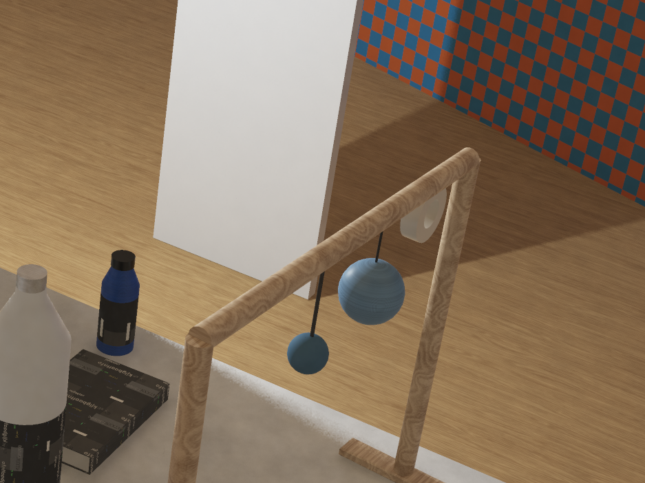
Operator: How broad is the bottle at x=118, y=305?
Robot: Roughly 0.05 metres.
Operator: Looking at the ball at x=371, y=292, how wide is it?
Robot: My estimate is 0.07 metres.
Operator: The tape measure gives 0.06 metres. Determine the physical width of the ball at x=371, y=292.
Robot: 0.06 metres
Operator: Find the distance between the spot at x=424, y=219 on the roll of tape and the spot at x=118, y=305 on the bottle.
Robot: Straight line: 0.47 metres.
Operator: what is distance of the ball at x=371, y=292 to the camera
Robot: 1.42 metres from the camera.
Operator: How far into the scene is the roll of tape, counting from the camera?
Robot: Depth: 1.5 metres.
